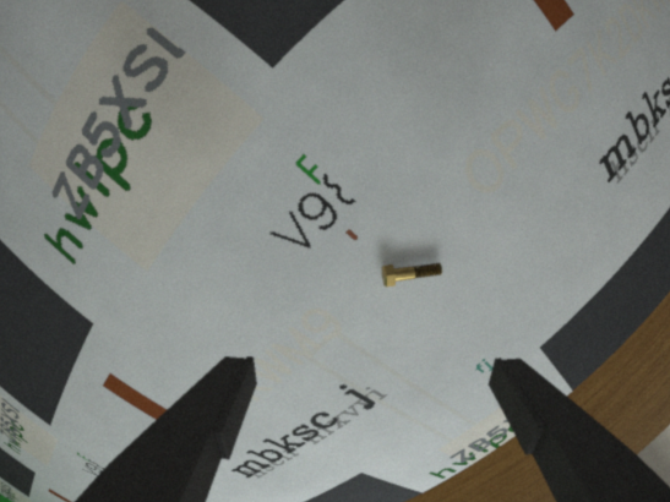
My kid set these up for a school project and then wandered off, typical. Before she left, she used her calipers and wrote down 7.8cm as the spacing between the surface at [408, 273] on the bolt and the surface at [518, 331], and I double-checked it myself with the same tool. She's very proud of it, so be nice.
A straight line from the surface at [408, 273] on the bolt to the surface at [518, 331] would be 7.8cm long.
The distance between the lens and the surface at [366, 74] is 10.6cm.
